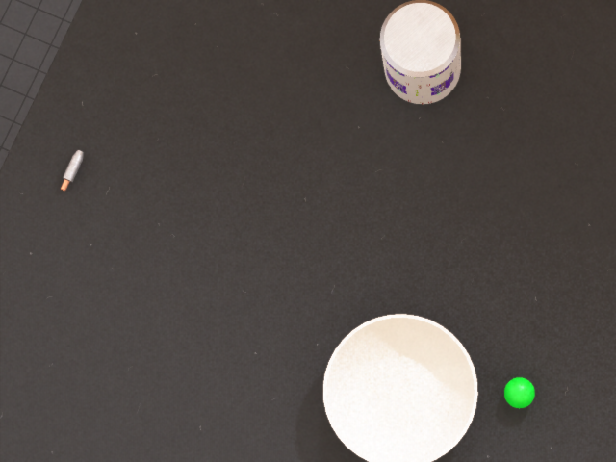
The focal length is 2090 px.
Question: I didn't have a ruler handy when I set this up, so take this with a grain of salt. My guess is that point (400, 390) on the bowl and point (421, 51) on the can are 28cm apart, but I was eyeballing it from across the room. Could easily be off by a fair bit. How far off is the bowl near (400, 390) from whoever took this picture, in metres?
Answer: around 1.97 m

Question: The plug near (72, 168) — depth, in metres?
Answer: around 2.03 m

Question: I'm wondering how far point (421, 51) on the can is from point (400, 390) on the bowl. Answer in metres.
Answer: around 0.32 m

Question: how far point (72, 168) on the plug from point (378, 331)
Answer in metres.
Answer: around 0.34 m

